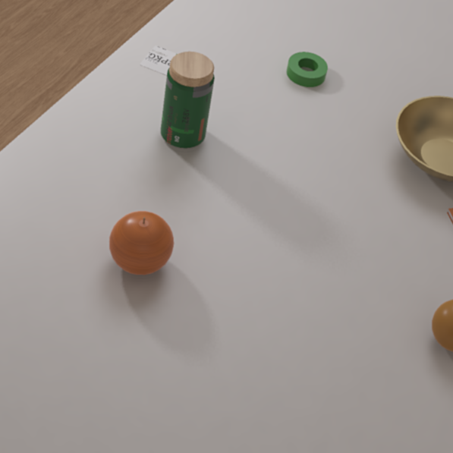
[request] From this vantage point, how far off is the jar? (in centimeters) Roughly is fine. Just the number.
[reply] 141
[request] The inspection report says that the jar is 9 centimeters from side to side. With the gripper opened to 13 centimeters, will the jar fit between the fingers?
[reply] yes
